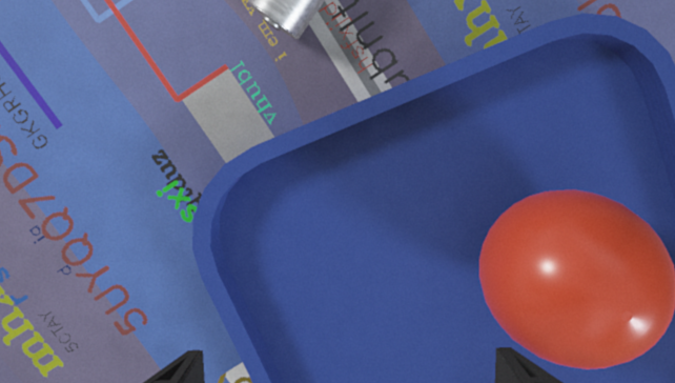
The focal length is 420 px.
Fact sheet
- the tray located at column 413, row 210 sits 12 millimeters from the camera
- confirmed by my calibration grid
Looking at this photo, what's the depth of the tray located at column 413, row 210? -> Roughly 165 millimeters. The 12 millimeters figure must have the wrong number or unit.
